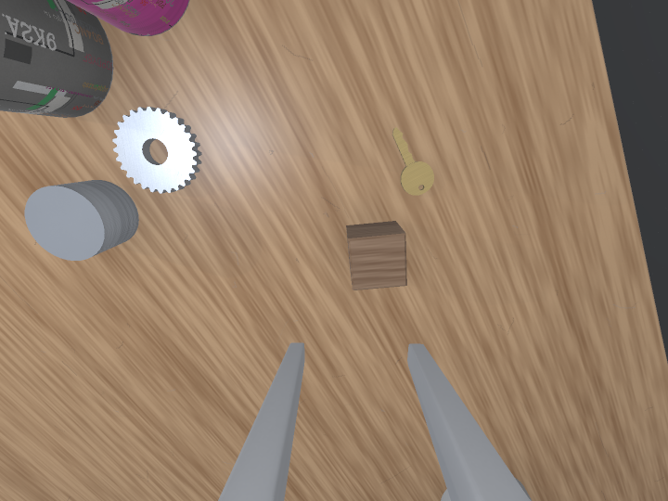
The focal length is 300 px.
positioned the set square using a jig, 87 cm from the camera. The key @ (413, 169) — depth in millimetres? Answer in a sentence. Its depth is about 208 millimetres.
